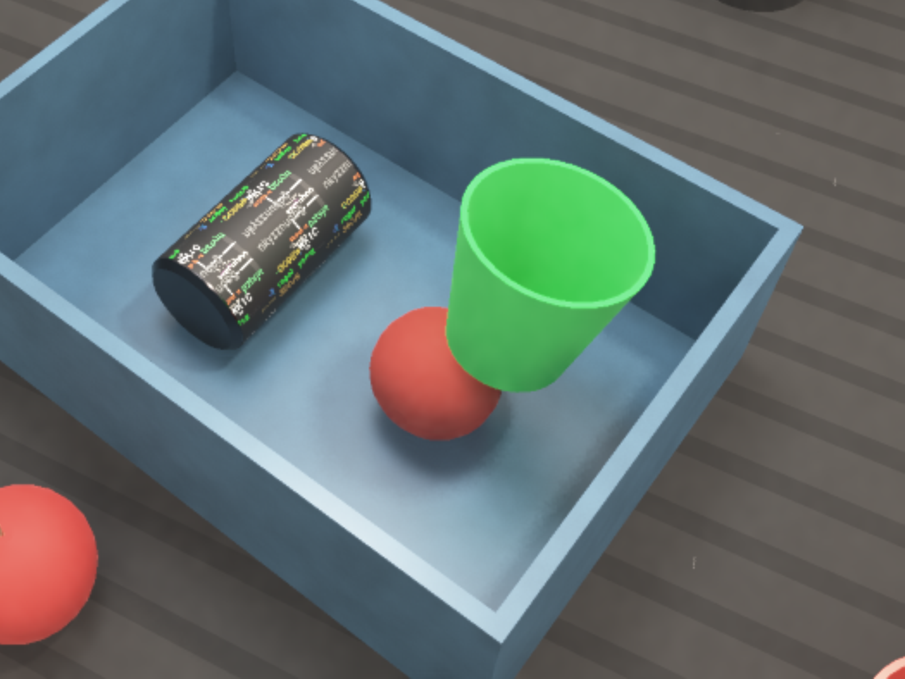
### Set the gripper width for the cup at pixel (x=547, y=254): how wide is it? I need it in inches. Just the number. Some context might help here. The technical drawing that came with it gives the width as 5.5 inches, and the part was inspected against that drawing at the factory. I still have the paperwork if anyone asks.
5.5

